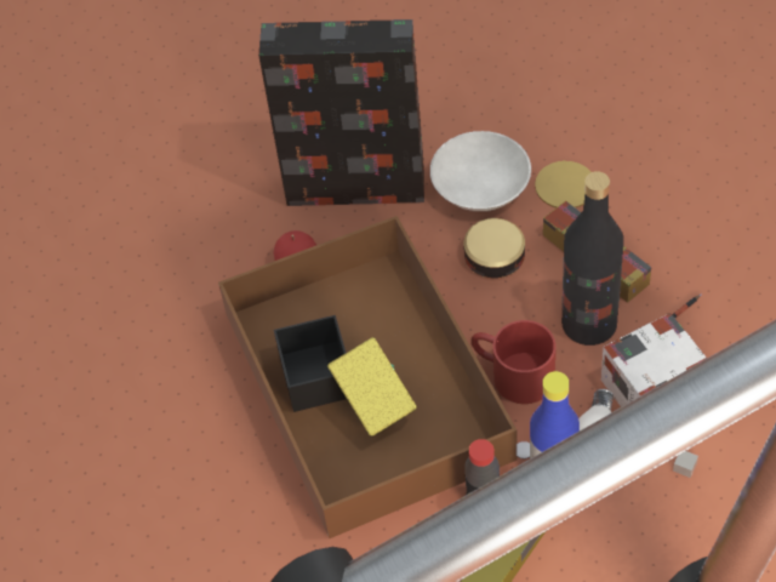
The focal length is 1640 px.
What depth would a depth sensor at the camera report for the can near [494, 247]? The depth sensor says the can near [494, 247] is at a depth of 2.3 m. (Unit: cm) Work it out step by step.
Depth = 230.0 cm (as stated)
So the depth is 230.0 cm.
